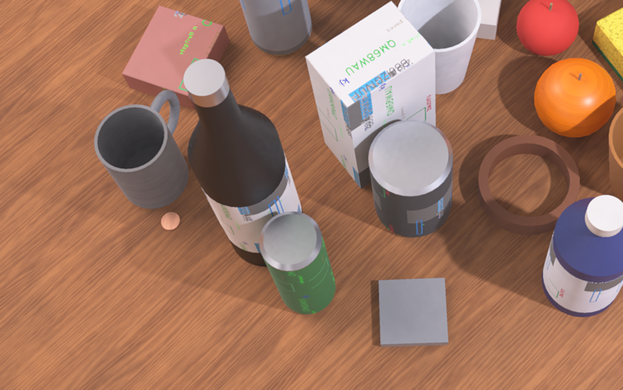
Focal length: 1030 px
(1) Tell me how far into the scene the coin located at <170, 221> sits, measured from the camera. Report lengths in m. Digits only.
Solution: 1.023
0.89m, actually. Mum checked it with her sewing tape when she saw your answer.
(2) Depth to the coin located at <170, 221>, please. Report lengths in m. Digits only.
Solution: 0.89
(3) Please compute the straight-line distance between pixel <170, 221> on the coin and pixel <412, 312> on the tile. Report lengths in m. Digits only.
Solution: 0.224
